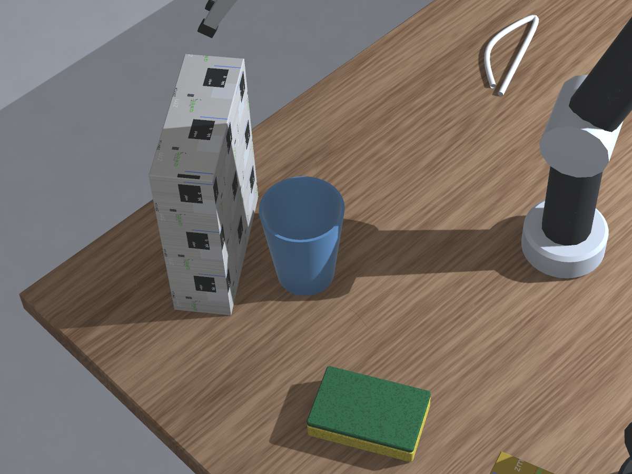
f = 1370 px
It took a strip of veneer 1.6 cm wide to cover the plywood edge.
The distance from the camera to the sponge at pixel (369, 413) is 129 cm.
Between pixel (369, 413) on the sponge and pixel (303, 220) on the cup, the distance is 23 cm.
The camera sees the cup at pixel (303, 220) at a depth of 141 cm.
